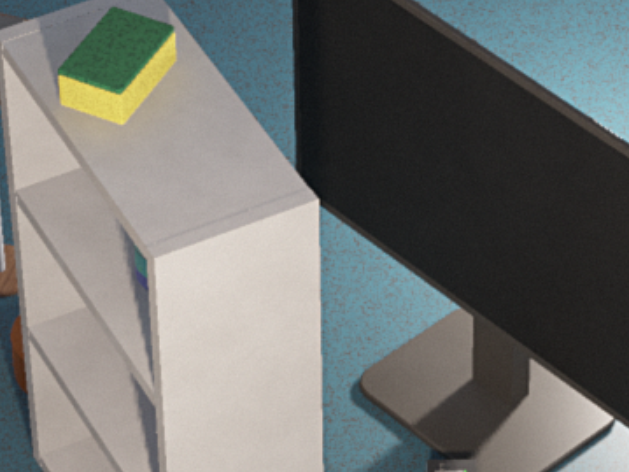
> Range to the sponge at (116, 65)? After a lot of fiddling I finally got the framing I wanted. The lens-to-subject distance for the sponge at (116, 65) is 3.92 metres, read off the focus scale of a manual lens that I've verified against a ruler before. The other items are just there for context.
3.92 metres
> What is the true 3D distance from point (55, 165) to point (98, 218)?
0.09 metres
